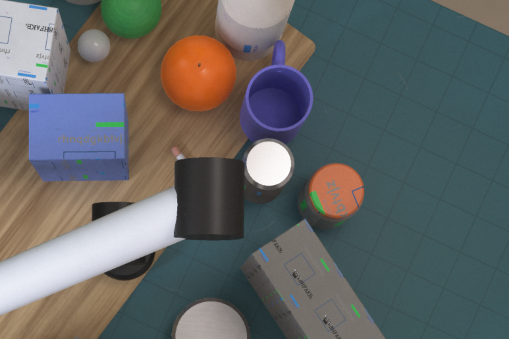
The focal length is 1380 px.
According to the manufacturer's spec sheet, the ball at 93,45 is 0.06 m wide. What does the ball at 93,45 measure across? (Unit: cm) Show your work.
True span = 6.0 cm, as given
No estimate is needed, so the answer is 6.0 cm.
